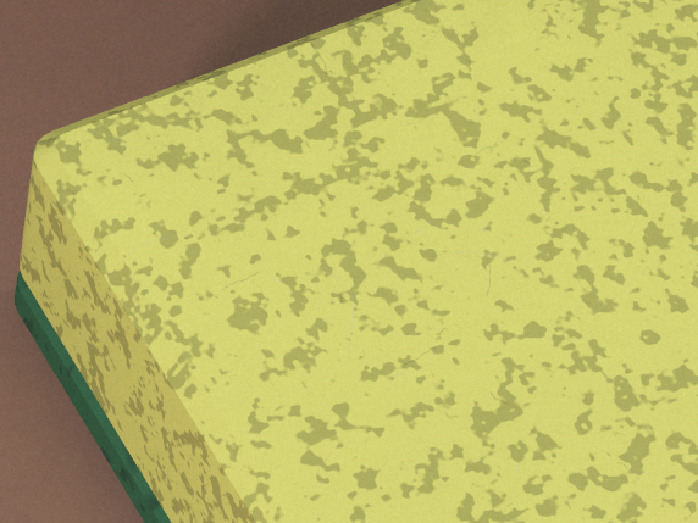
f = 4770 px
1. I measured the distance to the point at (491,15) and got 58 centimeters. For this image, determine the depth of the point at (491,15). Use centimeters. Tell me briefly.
58 centimeters from the camera.
